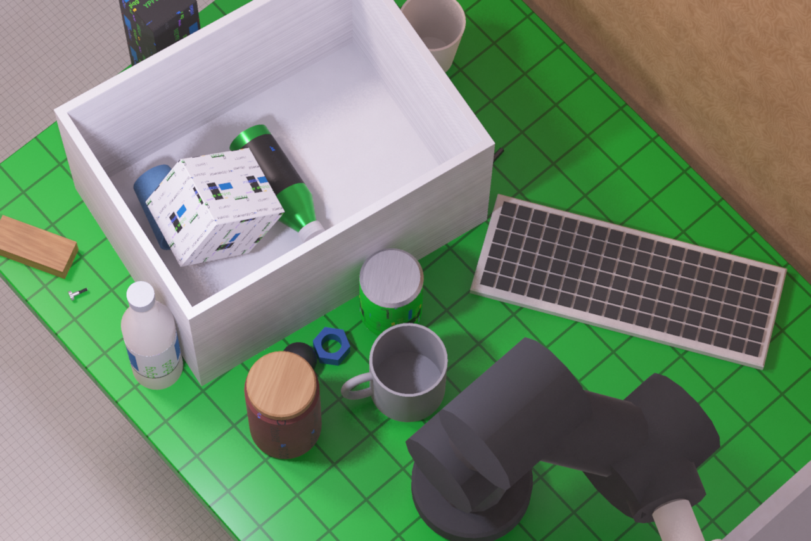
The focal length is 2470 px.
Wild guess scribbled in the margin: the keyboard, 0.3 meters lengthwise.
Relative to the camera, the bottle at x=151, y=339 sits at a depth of 2.8 meters.
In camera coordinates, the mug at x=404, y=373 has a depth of 2.9 meters.
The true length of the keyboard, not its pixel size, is 0.4 meters.
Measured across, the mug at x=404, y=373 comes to 0.1 meters.
